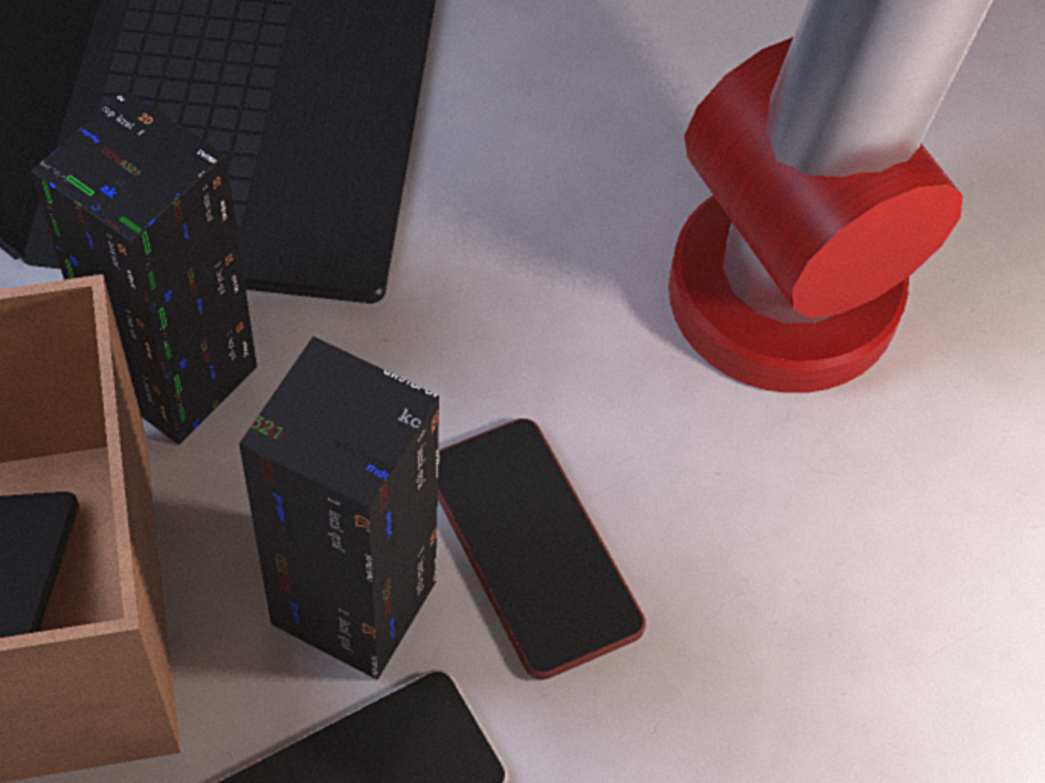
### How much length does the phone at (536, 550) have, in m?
Maybe 0.151 meters.

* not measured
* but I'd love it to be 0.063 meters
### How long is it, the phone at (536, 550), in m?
Somewhere around 0.151 meters.

